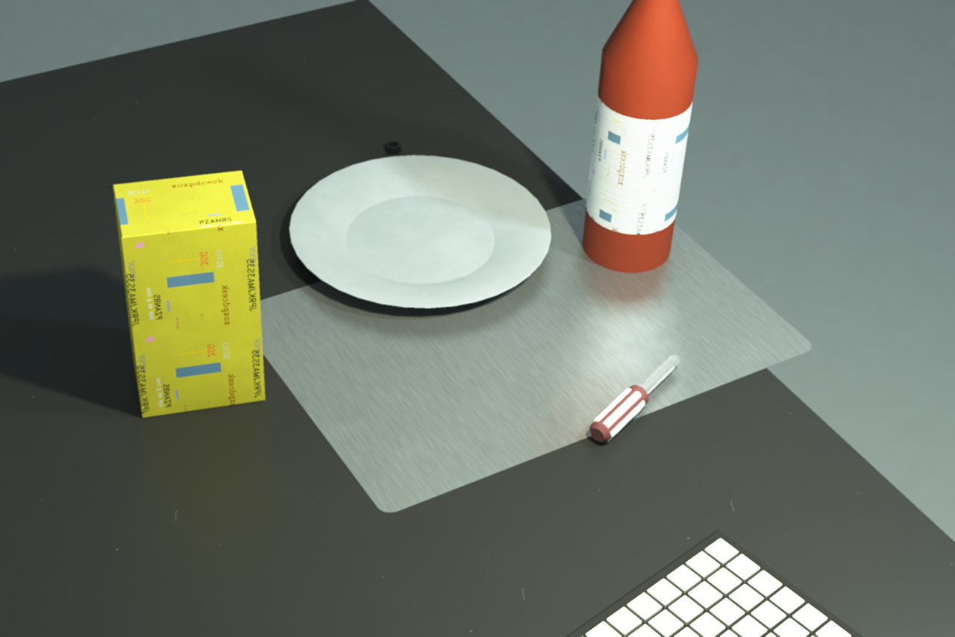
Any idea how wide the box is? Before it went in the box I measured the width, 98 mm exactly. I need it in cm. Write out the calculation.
Actual size ≈ 9.8 cm (your figure)
There's nothing to calculate: the width is 9.8 cm.
